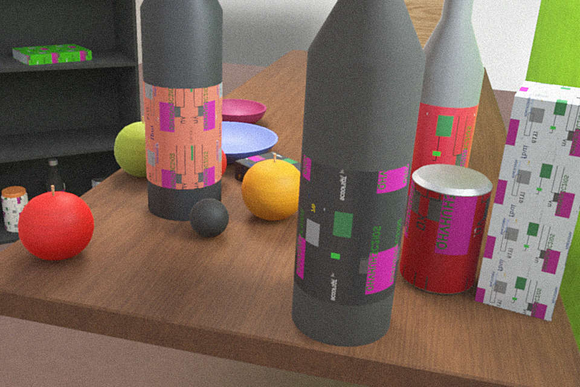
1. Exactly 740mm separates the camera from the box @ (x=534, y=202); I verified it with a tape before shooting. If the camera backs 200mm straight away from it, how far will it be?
940mm
